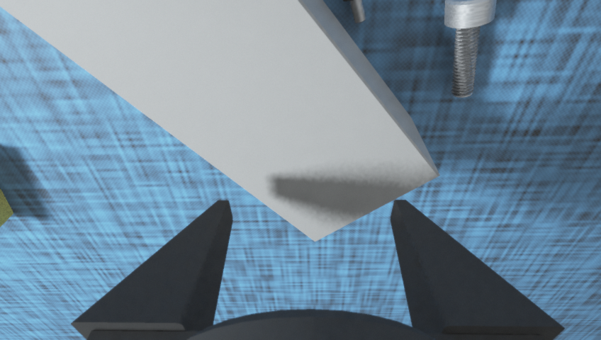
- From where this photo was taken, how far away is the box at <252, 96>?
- About 11.5 cm from the camera.
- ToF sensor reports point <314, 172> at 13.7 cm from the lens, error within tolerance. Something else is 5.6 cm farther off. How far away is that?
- Going by the figure you gave, it's 19.3 cm.
